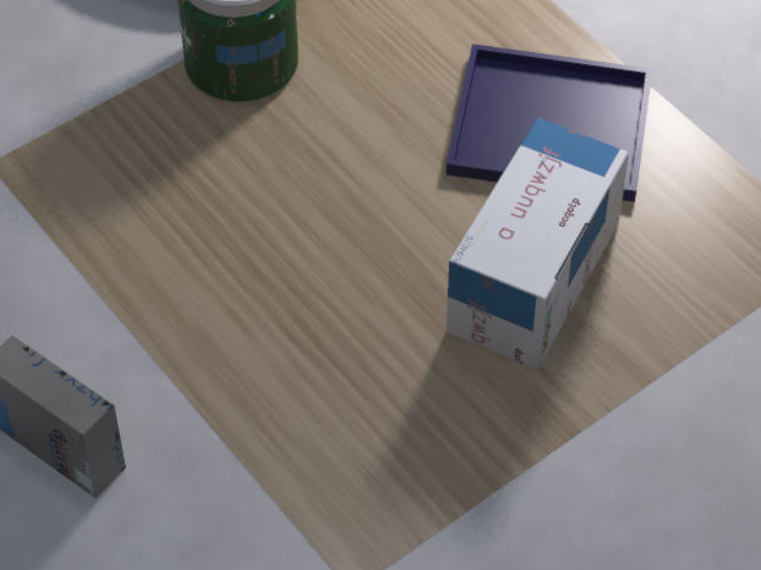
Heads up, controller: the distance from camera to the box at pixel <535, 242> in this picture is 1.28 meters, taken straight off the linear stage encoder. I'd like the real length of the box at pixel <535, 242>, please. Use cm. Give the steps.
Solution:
Distance from the camera ~ 128.0 cm (given)
Edges: (477, 344), (591, 138)
Apparent span = sqrt((591 - 477)**2 + (344 - 138)**2) = 235 px
Focal length ~ 1980 px
Real span = distance from the camera * apparent span / focal length = 128.0 * 235 / 1980 = 15.2 cm
